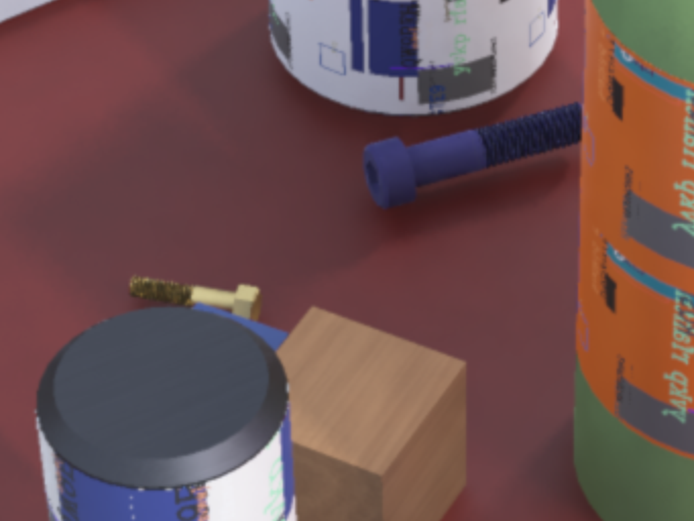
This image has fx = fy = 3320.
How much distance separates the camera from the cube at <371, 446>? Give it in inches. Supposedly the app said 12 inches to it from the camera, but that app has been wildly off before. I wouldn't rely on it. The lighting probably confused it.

32

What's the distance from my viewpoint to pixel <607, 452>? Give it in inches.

32

